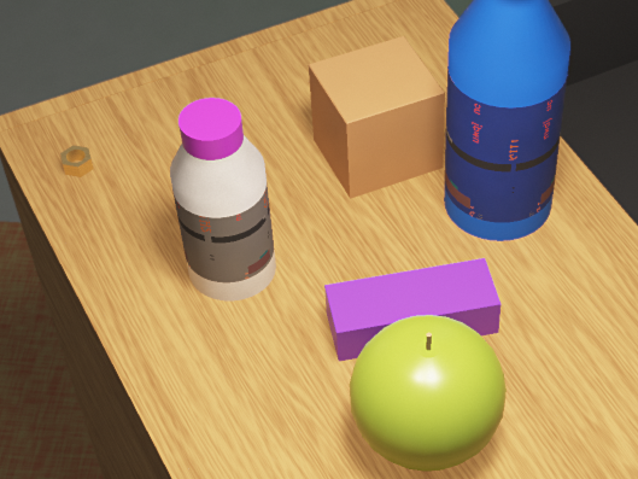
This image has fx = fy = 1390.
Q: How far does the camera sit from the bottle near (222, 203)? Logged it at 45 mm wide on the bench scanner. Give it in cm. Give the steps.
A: True span = 4.5 cm (your figure)
Endpoints: (176, 204), (267, 193)
Span in pixels = √((267 − 176)² + (204 − 193)²) = 92 px
Depth = focal length × true span / span in pixels = 1390 × 4.5 / 92 = 68.0 cm
